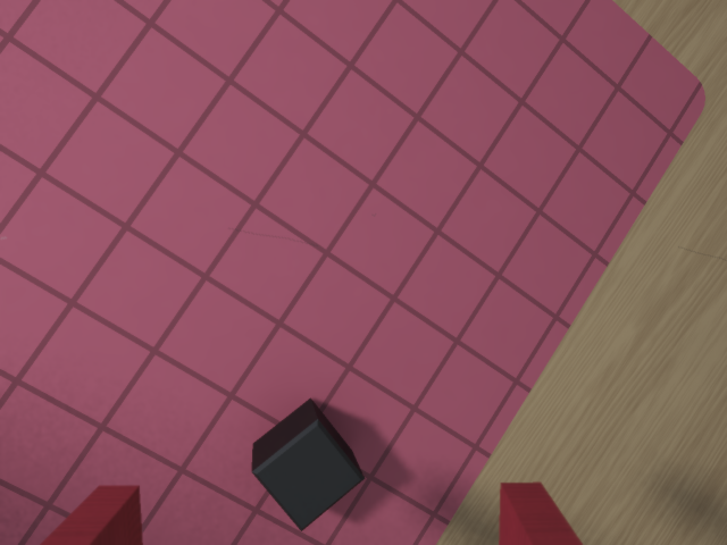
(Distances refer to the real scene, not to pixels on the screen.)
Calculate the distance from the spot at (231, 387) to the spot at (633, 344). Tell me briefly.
roughly 8.1 in
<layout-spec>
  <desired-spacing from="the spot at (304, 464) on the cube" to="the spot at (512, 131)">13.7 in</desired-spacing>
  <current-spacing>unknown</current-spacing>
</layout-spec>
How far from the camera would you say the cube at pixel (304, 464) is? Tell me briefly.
Looks like 7.7 in.
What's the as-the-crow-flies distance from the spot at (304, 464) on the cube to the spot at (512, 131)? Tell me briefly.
About 7 in apart.
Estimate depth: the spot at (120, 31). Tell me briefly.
Maybe 8.1 in.
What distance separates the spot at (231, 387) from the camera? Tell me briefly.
I'd say 8.7 in.
